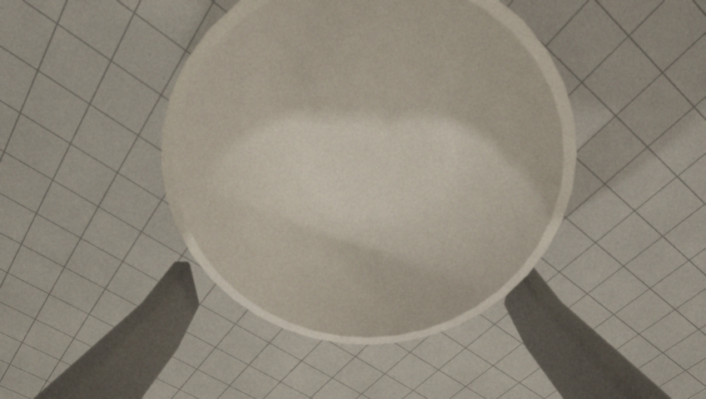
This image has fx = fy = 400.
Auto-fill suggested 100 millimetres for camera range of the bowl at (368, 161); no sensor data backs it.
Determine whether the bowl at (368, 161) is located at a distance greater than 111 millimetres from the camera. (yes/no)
Yes.

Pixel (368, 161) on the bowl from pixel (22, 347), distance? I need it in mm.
176 millimetres.

